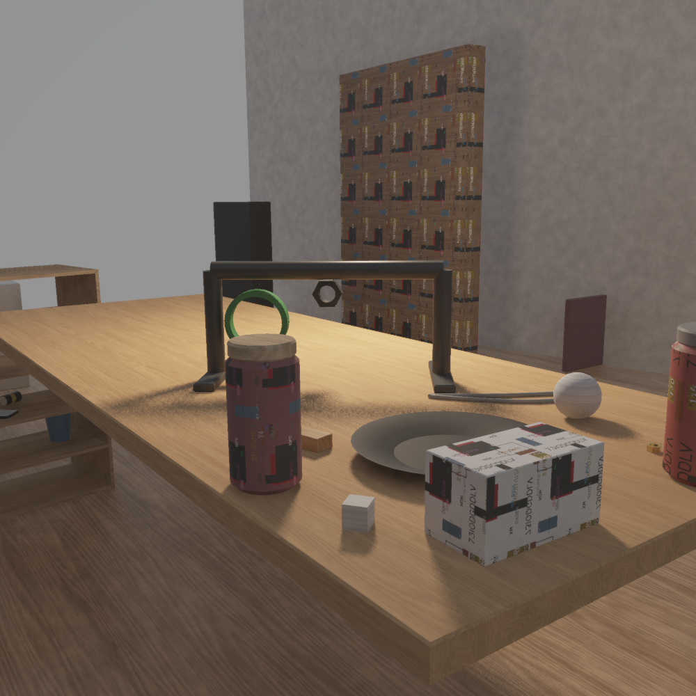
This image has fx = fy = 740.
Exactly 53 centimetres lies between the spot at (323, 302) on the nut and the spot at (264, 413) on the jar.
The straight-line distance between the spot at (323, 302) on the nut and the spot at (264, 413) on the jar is 53 centimetres.
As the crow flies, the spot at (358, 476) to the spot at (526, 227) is 450 centimetres.
